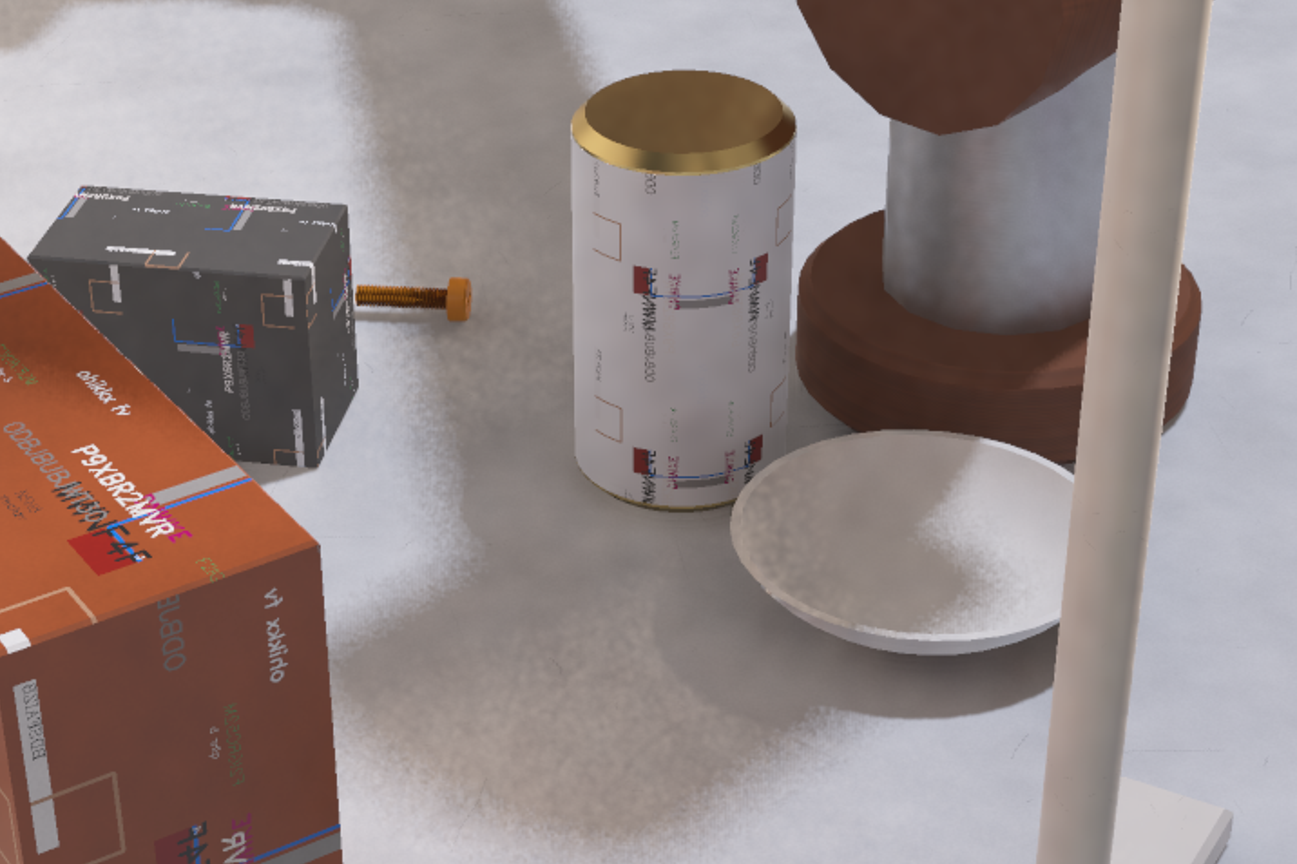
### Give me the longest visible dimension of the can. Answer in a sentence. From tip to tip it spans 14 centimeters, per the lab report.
It's 14 centimeters long.

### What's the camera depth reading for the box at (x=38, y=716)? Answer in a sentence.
The depth is 49 centimeters.

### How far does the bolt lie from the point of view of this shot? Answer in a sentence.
That's 101.6 centimeters.

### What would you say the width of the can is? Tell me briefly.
6.8 centimeters wide.

